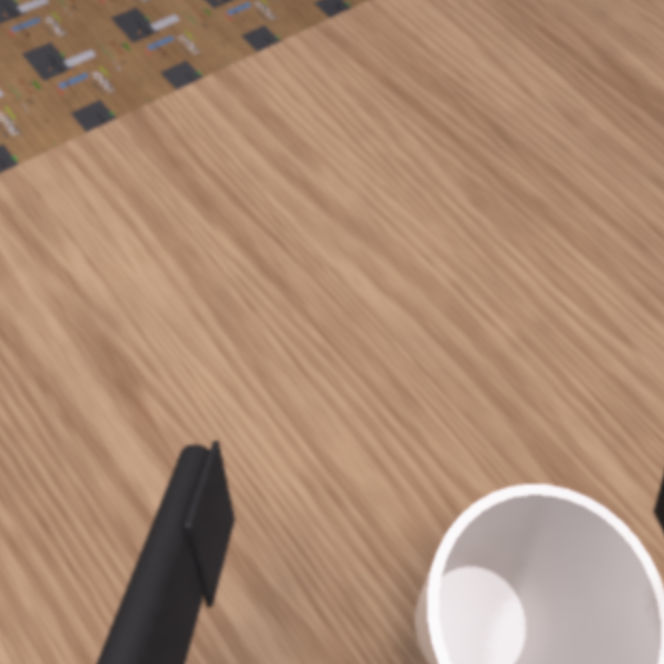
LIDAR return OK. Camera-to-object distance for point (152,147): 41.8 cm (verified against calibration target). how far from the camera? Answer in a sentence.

Relative to the camera, point (152,147) sits at a depth of 41.8 cm.

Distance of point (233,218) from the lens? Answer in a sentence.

The range from the camera to point (233,218) is 39.5 cm.

